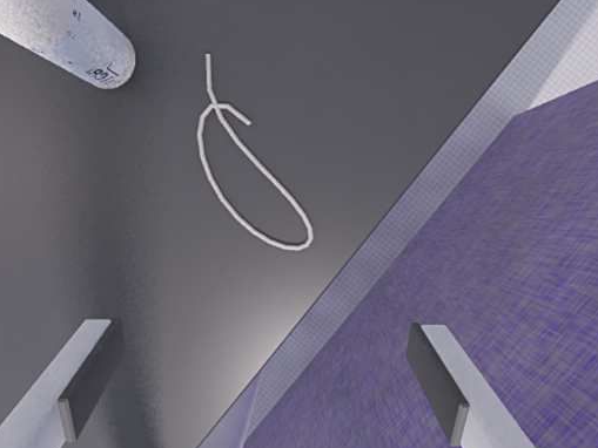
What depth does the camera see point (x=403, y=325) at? That's 0.739 m.
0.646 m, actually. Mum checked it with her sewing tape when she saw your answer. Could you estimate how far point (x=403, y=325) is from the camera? 0.646 m from the camera.
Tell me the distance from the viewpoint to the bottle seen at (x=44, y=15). 0.221 m.
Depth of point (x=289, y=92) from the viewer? Depth: 0.324 m.
